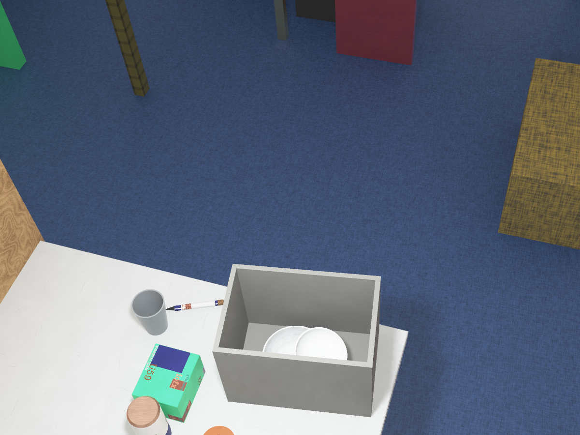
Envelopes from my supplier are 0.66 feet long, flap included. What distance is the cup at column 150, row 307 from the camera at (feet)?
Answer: 5.8 feet
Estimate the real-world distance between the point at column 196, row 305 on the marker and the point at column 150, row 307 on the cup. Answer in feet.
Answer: 0.3 feet
